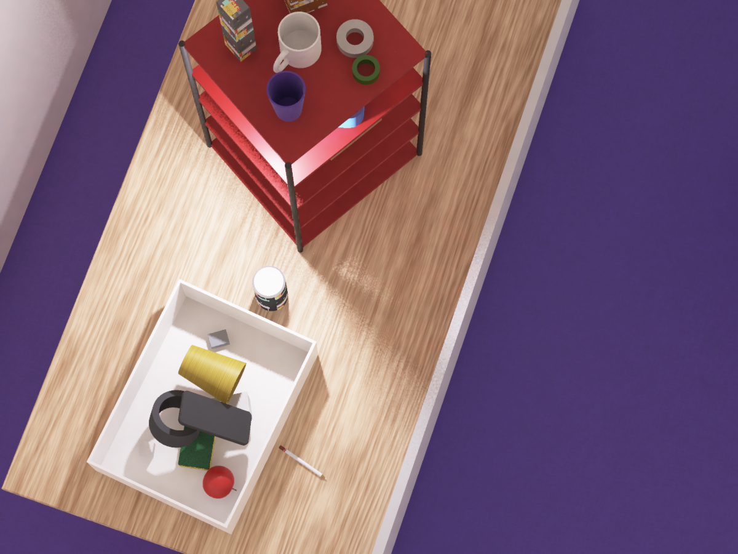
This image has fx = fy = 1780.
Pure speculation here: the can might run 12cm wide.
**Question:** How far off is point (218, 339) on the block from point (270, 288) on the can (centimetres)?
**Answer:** 17cm

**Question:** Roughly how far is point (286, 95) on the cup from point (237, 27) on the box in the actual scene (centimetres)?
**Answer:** 17cm

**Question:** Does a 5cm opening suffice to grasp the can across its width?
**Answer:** no

